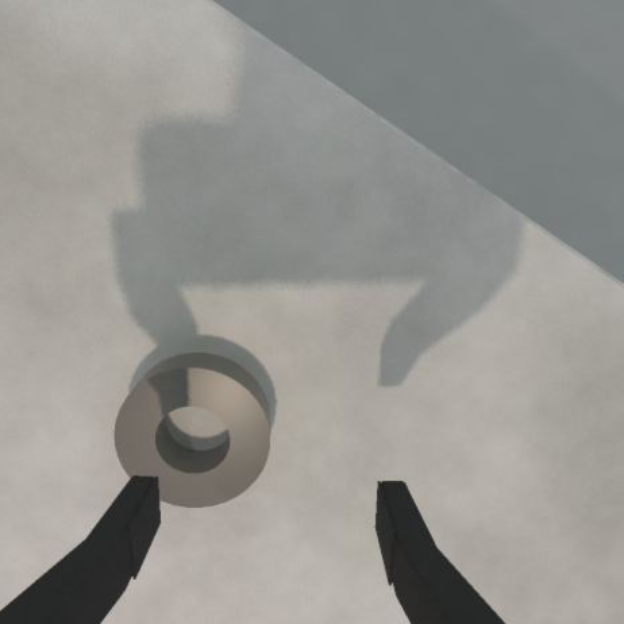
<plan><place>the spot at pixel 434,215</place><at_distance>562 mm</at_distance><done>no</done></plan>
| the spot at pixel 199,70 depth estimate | 176 mm |
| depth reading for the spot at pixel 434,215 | 197 mm |
